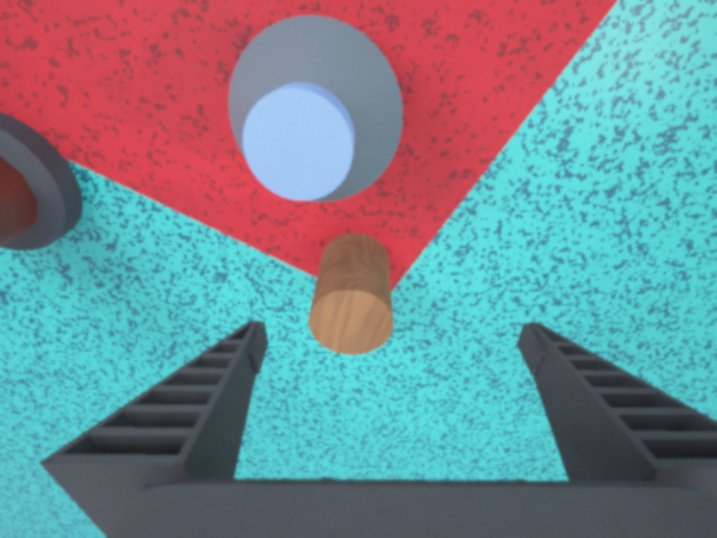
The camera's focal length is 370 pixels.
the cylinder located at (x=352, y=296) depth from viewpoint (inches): 8
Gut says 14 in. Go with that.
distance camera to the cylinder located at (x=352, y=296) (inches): 8
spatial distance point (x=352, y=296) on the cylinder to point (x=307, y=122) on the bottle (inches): 5
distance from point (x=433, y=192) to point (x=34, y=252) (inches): 12
